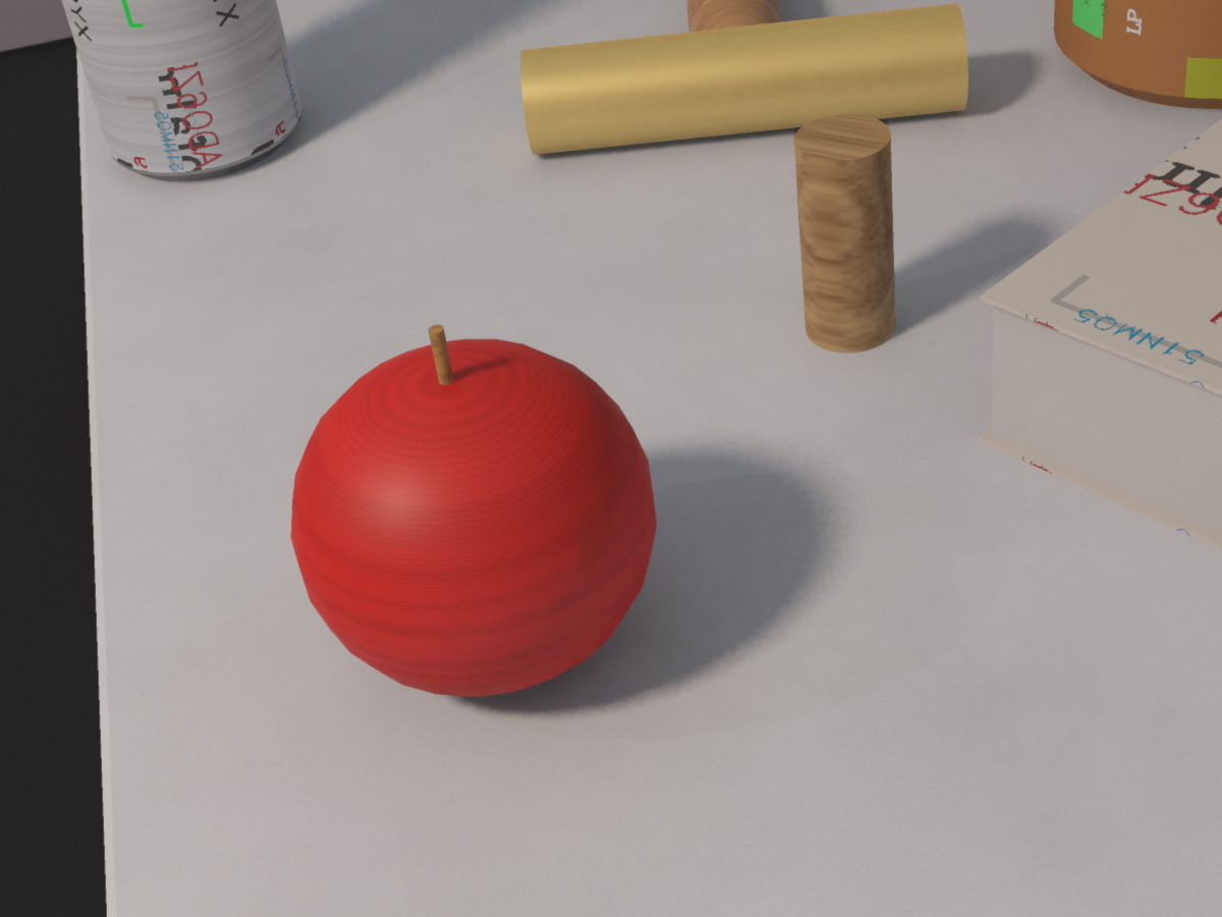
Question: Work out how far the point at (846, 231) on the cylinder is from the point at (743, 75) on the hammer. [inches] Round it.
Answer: 4 inches

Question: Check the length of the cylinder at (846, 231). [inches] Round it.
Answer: 2 inches

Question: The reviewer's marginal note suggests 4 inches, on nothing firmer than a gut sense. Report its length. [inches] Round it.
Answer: 2 inches

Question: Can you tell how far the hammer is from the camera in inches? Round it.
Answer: 18 inches

